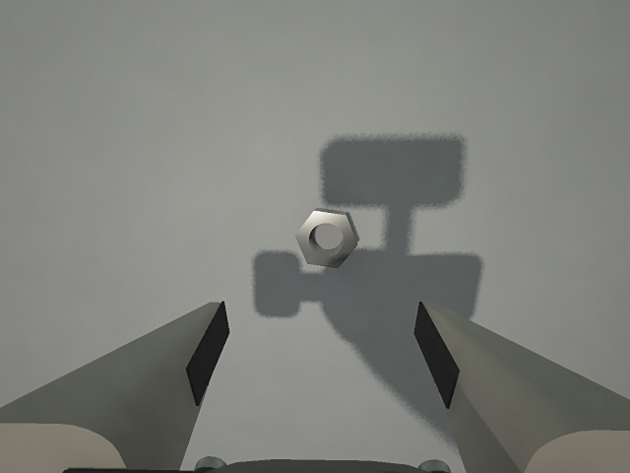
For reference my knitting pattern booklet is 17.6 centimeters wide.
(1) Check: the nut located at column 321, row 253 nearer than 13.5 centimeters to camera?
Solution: No
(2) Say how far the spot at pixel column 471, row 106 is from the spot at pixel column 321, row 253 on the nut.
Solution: 11.8 centimeters
